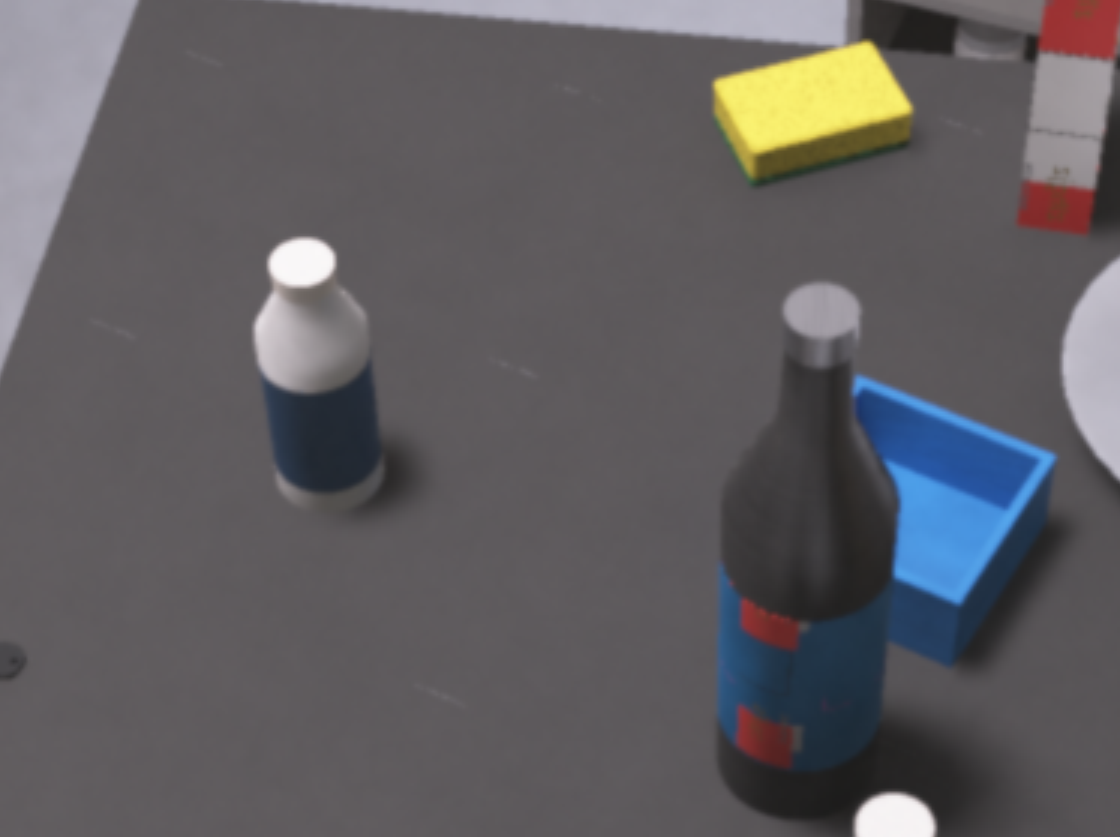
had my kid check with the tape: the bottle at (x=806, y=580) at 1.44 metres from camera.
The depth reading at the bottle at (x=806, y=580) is 1.44 metres.
